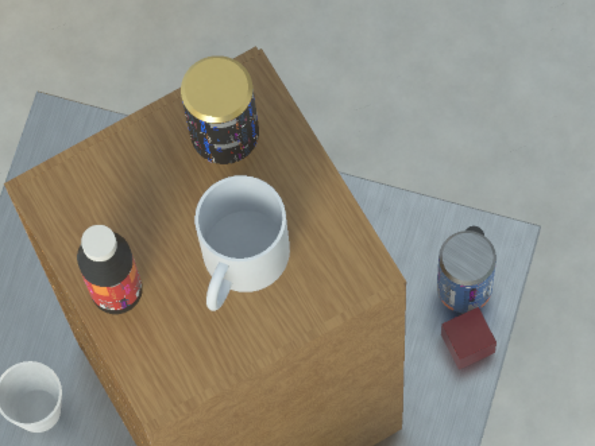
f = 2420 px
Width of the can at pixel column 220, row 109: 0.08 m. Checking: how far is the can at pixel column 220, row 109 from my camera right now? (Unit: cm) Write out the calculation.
Real span ≈ 8.0 cm, as given
Edges: (186, 116), (254, 103)
Apparent span = √((254 - 186)² + (116 - 103)²) = 69 px
Distance from the camera = focal length · real span / apparent span = 2420 · 8.0 / 69 = 280.6 cm
